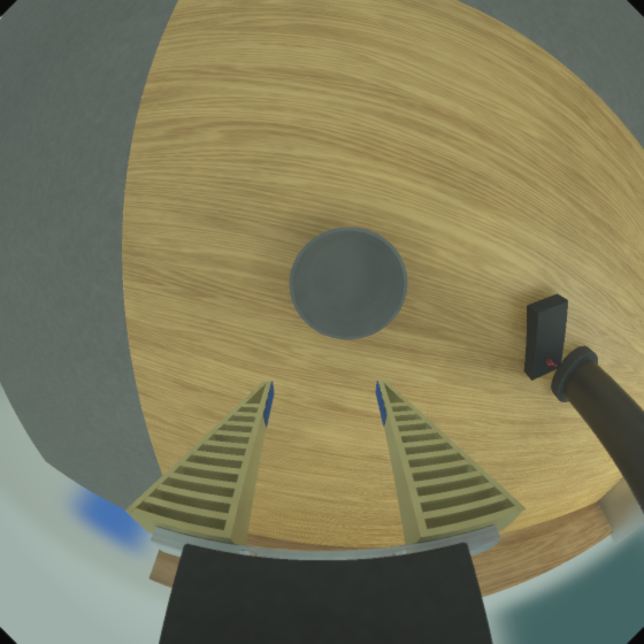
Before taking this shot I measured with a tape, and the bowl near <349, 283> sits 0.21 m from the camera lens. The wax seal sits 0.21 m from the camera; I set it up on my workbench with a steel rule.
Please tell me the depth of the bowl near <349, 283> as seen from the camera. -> 0.21 m.
